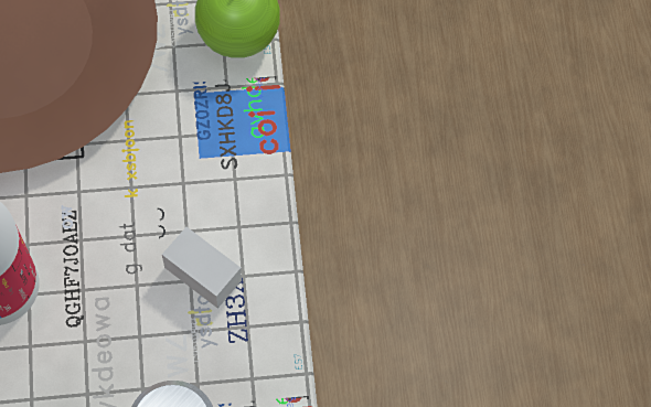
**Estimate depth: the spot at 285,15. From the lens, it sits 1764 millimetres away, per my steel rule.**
1764 millimetres

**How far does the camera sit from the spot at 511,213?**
around 1674 millimetres

